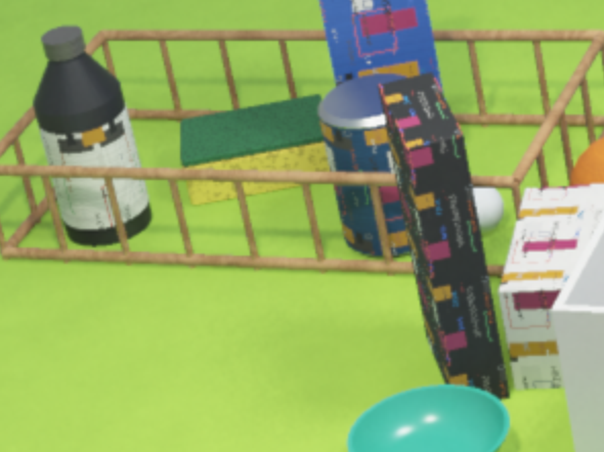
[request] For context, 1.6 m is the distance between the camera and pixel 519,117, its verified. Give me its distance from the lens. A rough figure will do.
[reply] The z-distance from the camera to pixel 519,117 is 1.6 m.
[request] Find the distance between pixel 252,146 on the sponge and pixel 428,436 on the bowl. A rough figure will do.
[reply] The distance from pixel 252,146 on the sponge to pixel 428,436 on the bowl is 0.3 m.
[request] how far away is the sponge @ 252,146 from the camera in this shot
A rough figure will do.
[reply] Along the camera's viewing axis, the sponge @ 252,146 is 1.6 m out.
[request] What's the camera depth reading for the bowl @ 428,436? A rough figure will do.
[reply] The distance between the lens and the bowl @ 428,436 is 1.3 m.
